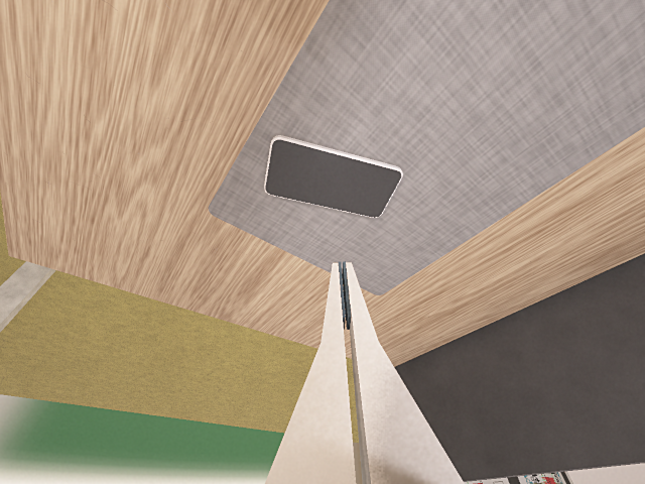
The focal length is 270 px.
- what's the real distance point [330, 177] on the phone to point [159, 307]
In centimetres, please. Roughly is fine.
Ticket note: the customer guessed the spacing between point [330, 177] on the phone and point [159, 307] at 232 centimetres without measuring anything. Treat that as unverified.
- 189 centimetres.
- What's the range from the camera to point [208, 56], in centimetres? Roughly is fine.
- 24 centimetres.
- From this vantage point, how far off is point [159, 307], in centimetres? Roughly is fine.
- 178 centimetres.
